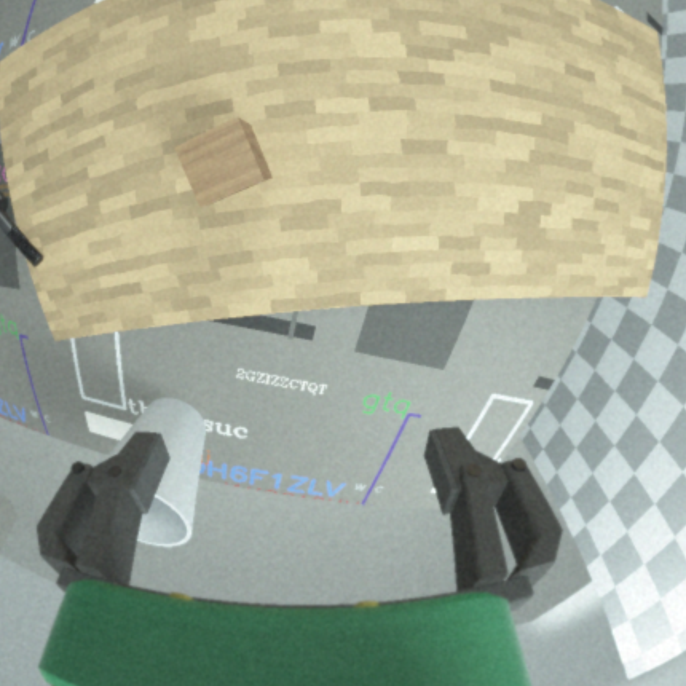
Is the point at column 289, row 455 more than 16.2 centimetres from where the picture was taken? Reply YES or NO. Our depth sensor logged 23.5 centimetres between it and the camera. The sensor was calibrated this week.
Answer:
YES
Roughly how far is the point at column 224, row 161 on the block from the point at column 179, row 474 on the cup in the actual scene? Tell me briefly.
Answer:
15.2 centimetres
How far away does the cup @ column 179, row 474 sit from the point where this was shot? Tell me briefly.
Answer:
The depth is 16 centimetres.
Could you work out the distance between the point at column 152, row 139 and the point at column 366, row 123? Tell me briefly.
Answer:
It comes to 10.2 centimetres.
